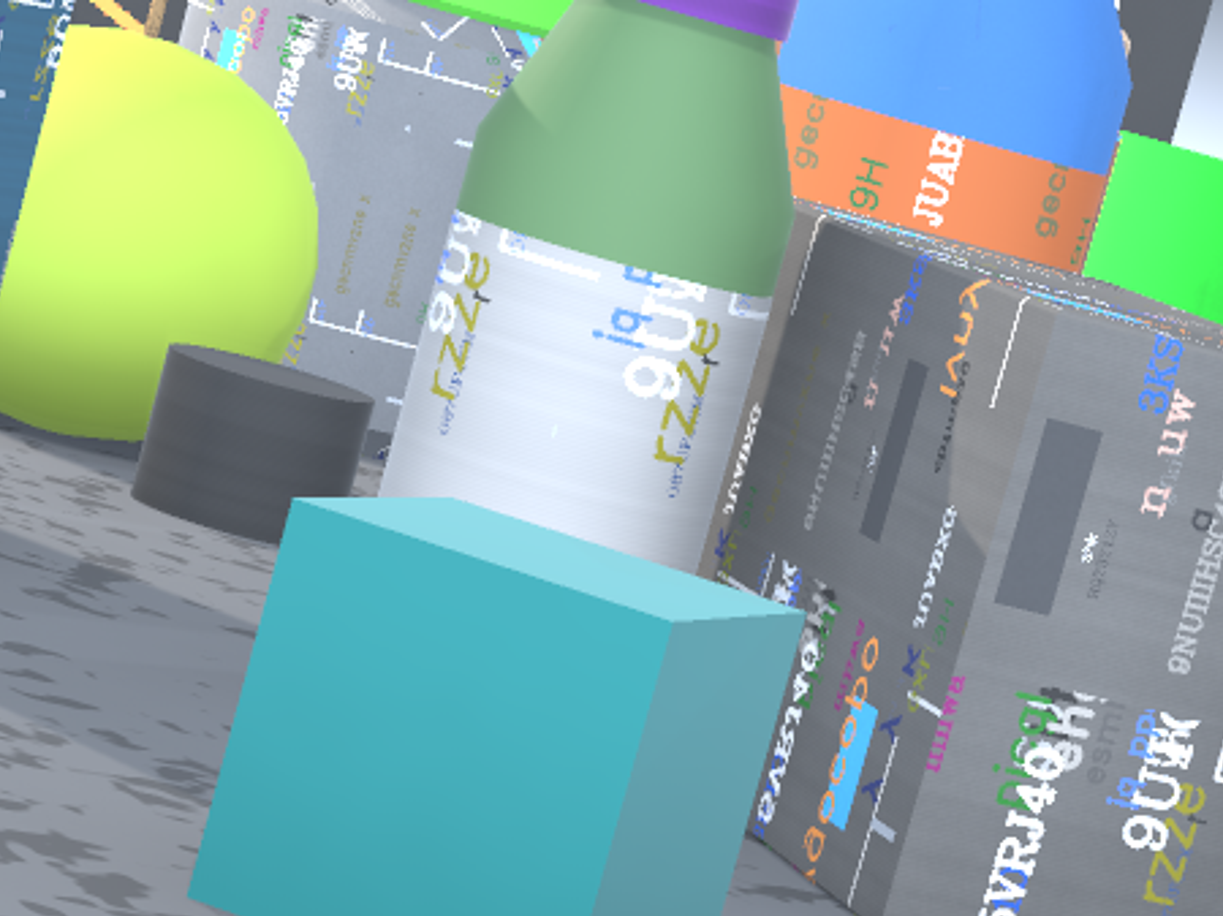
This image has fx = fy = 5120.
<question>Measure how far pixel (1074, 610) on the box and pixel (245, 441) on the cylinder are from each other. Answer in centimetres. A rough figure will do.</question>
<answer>24</answer>
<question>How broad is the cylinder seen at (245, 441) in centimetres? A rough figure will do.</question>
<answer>3</answer>
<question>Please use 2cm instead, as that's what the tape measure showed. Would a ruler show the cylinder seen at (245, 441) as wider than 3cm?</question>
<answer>no</answer>
